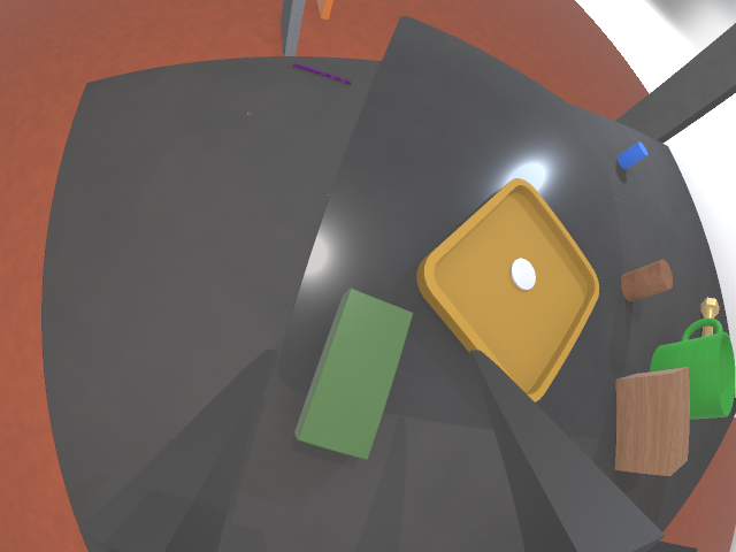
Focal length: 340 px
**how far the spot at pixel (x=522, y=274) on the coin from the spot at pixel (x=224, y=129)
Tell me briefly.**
Somewhere around 245 millimeters.

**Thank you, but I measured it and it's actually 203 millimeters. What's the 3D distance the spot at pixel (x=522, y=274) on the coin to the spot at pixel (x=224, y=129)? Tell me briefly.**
It comes to 203 millimeters.

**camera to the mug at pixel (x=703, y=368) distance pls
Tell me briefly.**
168 millimeters from the camera.

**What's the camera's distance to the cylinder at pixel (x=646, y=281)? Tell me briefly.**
208 millimeters from the camera.

